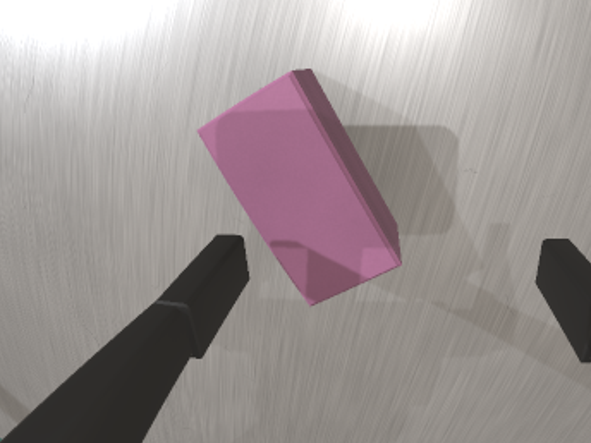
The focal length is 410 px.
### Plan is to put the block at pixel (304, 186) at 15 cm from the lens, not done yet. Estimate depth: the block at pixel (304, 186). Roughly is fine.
12 cm

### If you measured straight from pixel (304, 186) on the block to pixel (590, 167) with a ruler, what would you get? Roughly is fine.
11 cm

